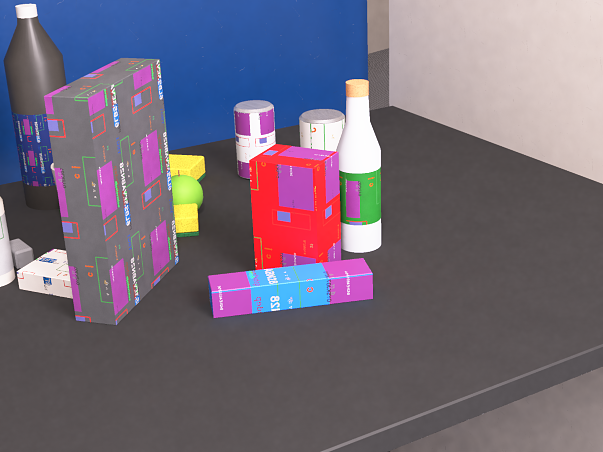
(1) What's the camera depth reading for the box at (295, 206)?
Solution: About 1200 millimetres.
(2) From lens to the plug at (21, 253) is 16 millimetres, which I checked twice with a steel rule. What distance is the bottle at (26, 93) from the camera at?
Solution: About 1450 millimetres.
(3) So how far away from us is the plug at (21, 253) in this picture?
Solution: That 16 millimetres doesn't fit this picture. I'd estimate 1308 millimetres.
